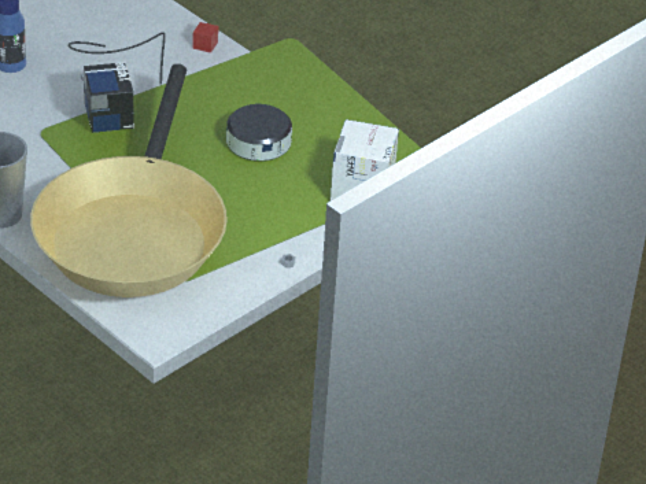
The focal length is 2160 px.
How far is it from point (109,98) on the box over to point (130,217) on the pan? 0.2 m
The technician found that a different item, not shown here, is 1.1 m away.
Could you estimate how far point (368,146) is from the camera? 2.7 m
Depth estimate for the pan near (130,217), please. 2.7 m
